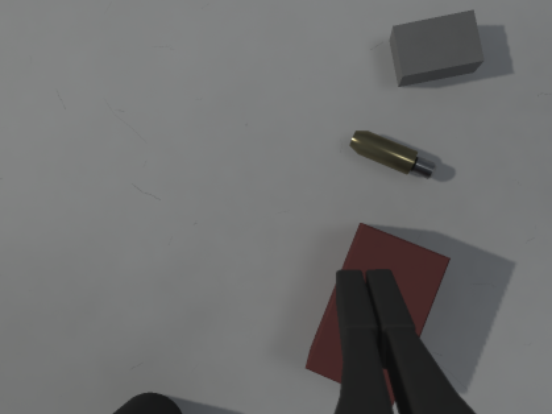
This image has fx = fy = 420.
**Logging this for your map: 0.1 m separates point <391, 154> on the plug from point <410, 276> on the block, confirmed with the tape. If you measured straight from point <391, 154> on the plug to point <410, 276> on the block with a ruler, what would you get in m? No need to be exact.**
0.1 m

